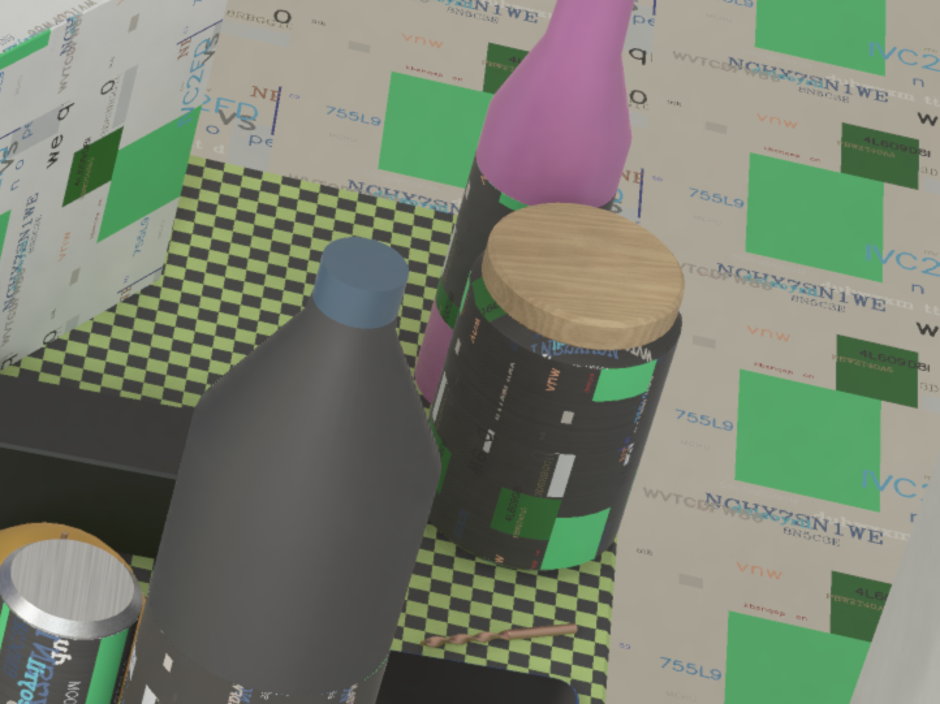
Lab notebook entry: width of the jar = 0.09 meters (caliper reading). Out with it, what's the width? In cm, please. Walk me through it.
Physical size = 9.0 cm, as given
Answer: 9.0 cm
